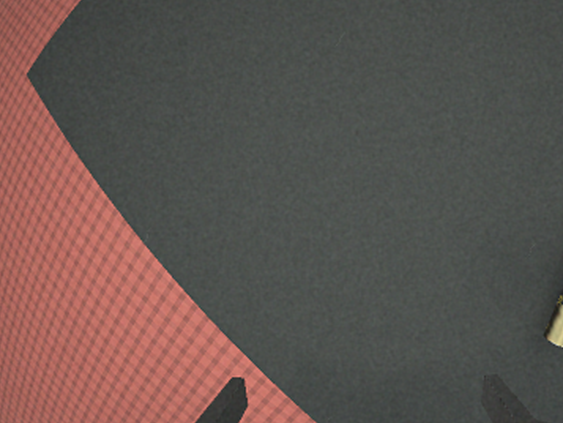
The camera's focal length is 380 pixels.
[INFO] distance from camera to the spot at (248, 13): 22.1 cm.
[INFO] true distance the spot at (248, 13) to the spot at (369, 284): 18.3 cm.
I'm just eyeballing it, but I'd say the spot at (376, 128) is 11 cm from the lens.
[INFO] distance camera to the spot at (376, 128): 20.6 cm.
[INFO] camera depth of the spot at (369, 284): 20.9 cm.
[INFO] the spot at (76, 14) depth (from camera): 25.3 cm.
